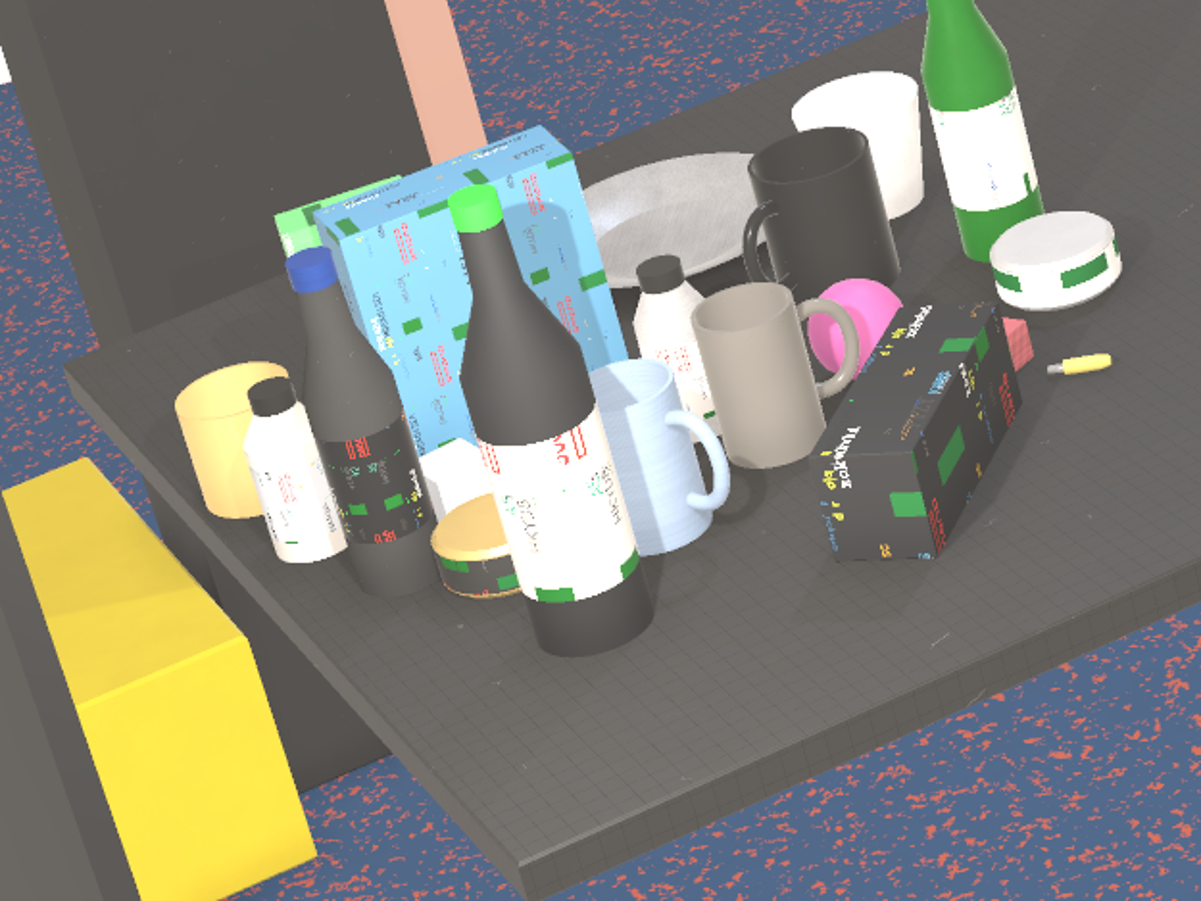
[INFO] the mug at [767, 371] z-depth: 3.3 m.
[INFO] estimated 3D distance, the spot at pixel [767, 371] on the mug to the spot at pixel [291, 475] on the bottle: 0.3 m.
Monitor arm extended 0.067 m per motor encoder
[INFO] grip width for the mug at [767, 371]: 0.1 m.
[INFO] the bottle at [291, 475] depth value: 3.3 m.
